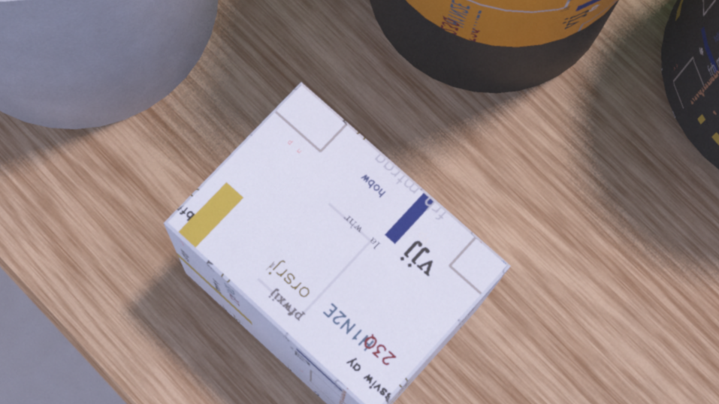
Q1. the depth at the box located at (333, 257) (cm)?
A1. 32.4 centimeters

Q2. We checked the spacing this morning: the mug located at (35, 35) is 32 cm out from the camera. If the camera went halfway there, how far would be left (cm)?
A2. 16 centimeters

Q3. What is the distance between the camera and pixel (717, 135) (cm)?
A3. 37.6 centimeters

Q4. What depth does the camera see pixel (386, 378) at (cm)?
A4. 31.4 centimeters

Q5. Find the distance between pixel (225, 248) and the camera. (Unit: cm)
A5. 32 centimeters

